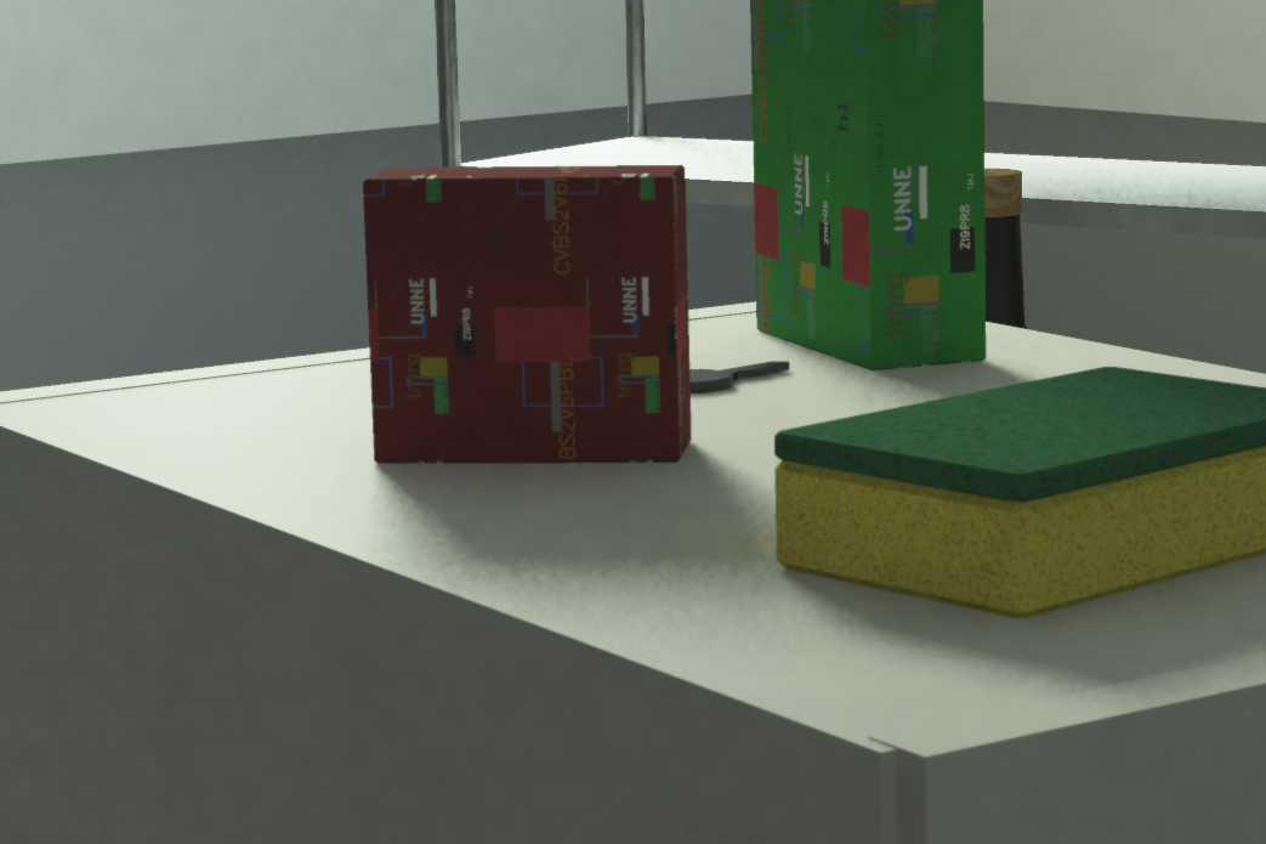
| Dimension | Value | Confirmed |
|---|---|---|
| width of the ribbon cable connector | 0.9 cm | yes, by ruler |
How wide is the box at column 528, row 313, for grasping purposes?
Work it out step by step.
Depth: about 86.2 cm
Endpoints: (368, 316), (687, 313)
Span in pixels = sqrt((687 - 368)^2 + (316 - 313)^2) = 319 px
Focal length: about 3370 px
True span = depth * span in pixels / focal length = 86.2 * 319 / 3370 = 8.2 cm
